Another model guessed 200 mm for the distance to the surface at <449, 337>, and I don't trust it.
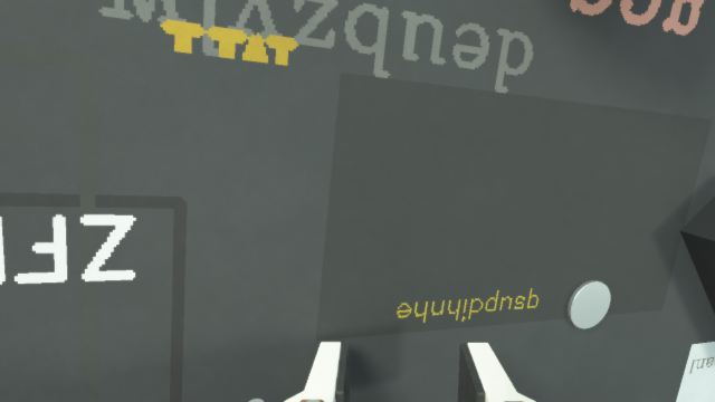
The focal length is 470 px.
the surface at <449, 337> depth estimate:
180 mm
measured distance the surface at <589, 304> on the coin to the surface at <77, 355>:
190 mm
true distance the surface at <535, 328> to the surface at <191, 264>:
139 mm
